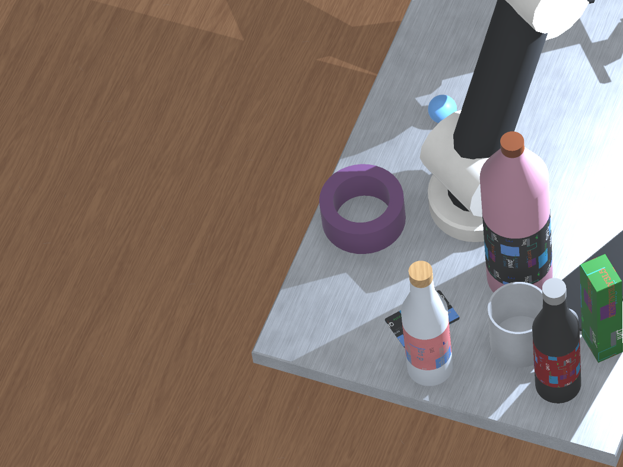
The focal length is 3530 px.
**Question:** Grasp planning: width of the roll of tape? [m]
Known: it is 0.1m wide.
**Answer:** 0.1m

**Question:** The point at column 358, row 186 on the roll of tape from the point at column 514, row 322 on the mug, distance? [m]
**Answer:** Approx. 0.3m

